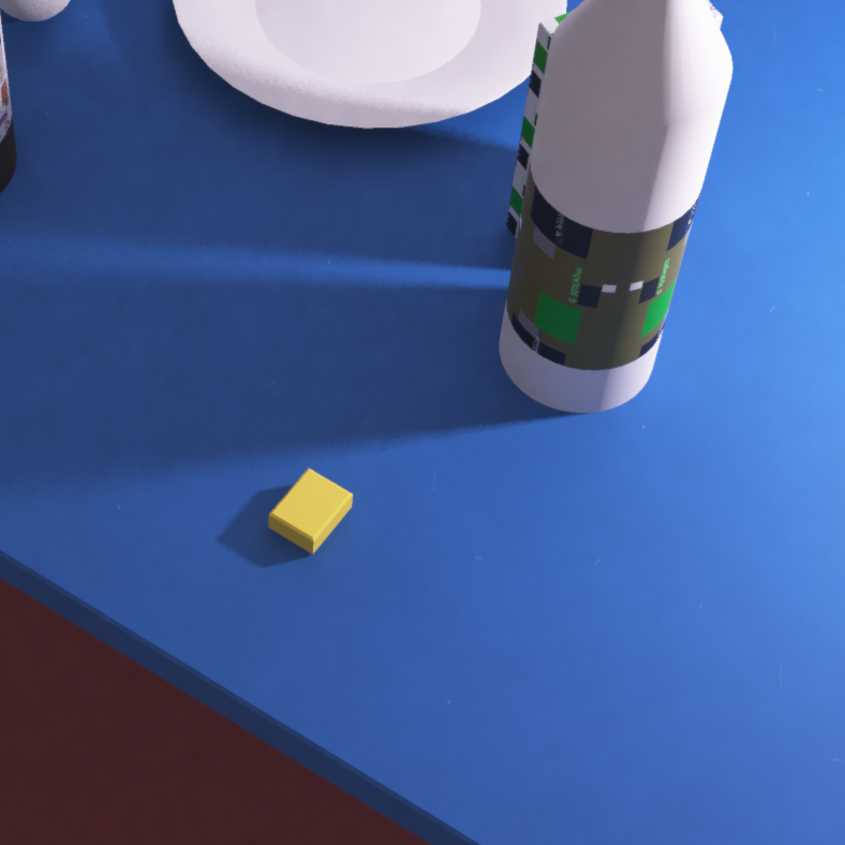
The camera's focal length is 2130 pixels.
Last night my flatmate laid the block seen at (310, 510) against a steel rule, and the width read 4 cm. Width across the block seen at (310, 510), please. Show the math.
Real span = 4.0 cm (from the question)
There's nothing to calculate: the width is 4.0 cm.
